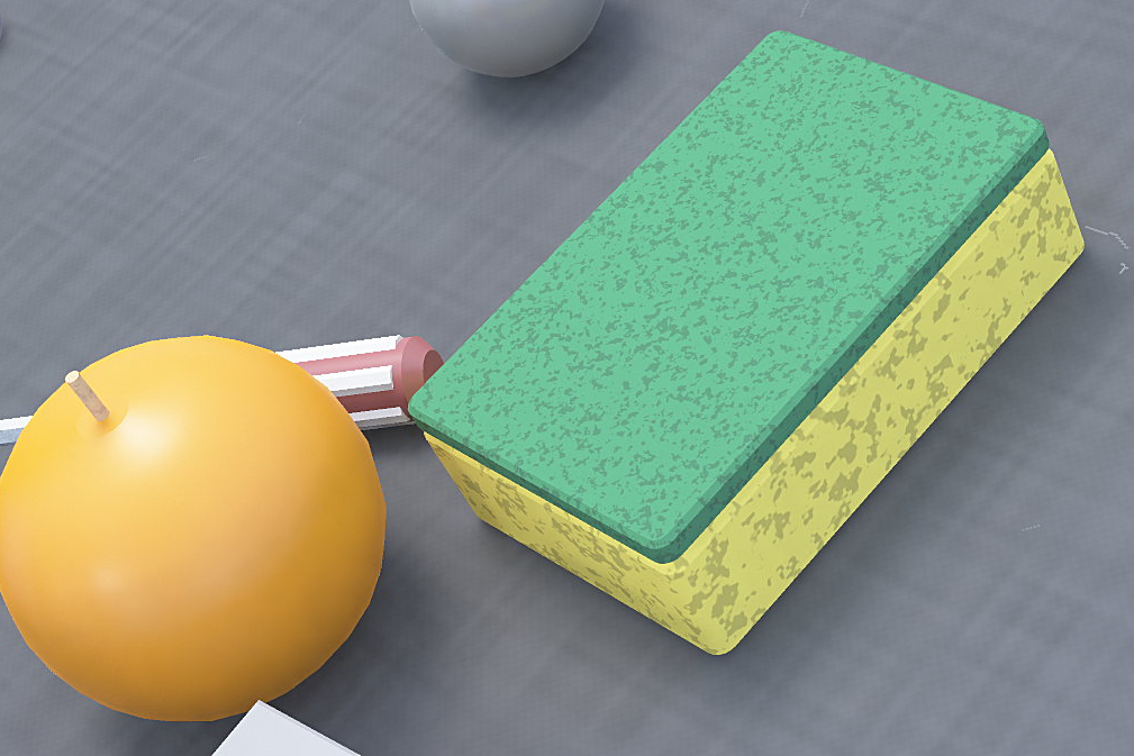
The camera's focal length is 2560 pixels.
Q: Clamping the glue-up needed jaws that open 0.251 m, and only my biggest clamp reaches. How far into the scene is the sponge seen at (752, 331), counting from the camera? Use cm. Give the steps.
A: Physical size ≈ 11.0 cm
Opposite edges: (543, 555), (953, 90)
Size in the image = √((953 − 543)² + (555 − 90)²) = 620 px
Depth = focal length × physical size ÷ size in the image = 2560 × 11.0 ÷ 620 = 45.4 cm
